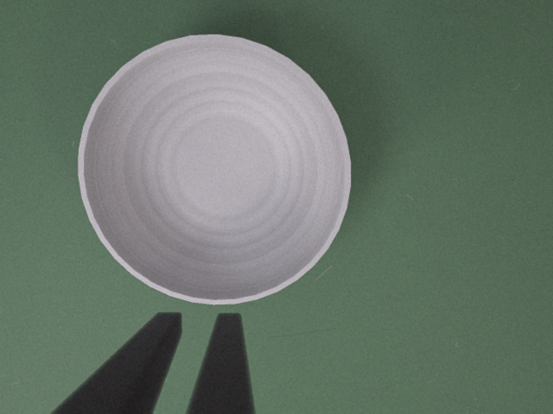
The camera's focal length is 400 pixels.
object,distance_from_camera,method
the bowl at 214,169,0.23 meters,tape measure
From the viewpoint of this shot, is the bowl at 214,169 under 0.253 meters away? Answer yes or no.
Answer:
yes
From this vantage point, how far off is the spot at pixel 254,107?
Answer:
The camera is separated from the spot at pixel 254,107 by 0.22 meters.
